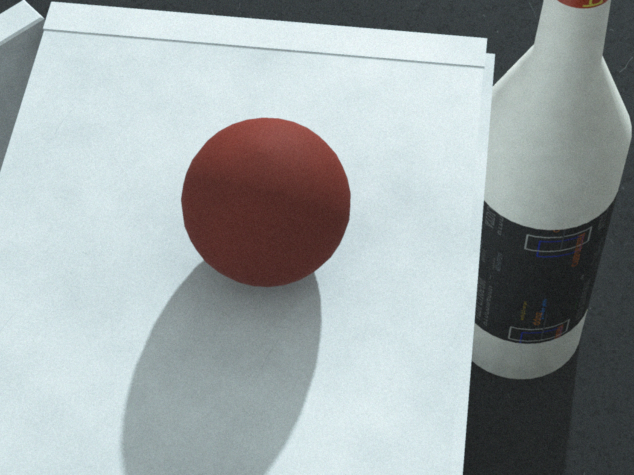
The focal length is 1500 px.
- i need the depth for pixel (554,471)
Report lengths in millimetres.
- About 837 millimeters from the camera.
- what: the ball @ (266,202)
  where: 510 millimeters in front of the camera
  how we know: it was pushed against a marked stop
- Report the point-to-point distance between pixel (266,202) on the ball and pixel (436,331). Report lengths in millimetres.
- It comes to 84 millimeters.
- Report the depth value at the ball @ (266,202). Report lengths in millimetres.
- No need to estimate: it's 510 millimeters.
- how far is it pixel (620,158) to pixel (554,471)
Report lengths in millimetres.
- I get 218 millimeters.
